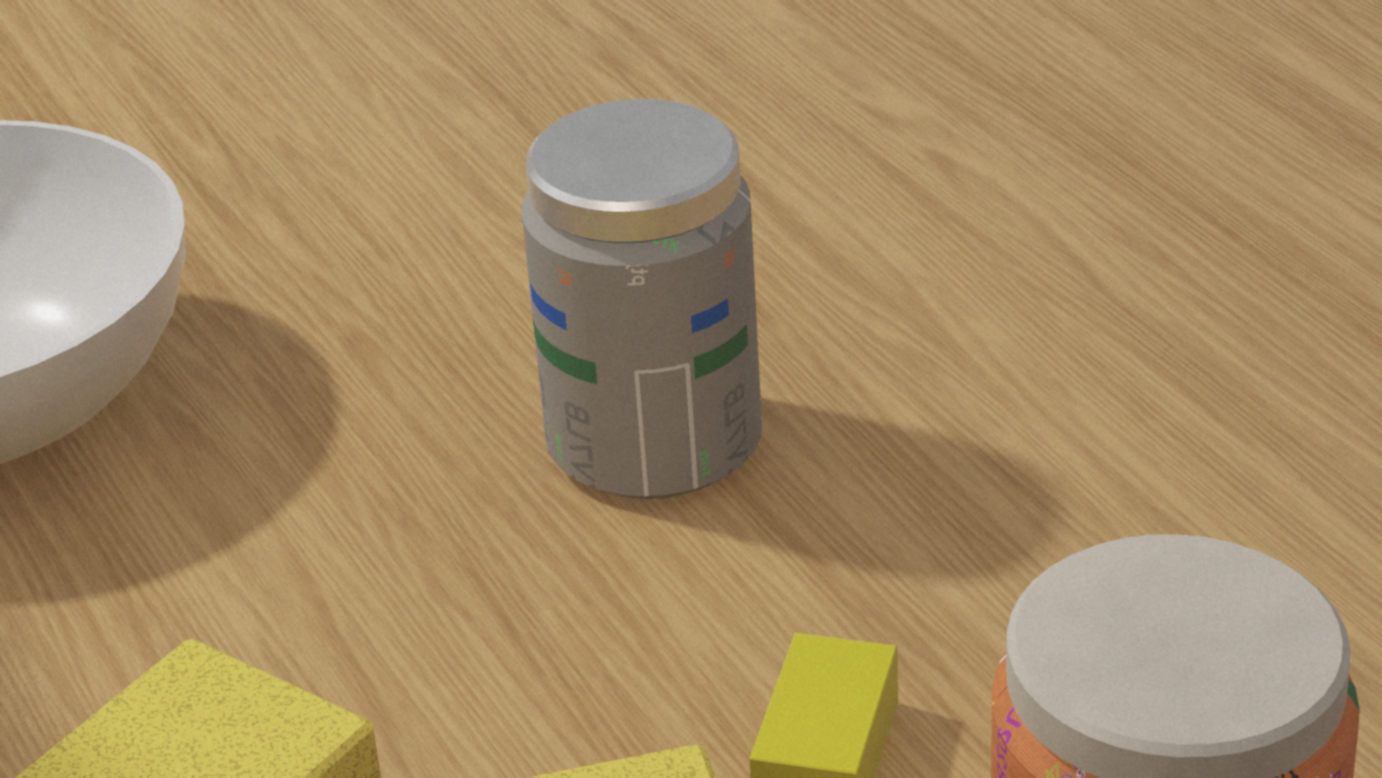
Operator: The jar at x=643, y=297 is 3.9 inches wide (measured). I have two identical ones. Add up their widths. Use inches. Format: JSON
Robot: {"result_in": 7.8}
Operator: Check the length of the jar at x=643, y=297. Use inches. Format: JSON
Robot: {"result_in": 7.1}
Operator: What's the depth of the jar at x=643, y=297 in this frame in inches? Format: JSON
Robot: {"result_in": 49.1}
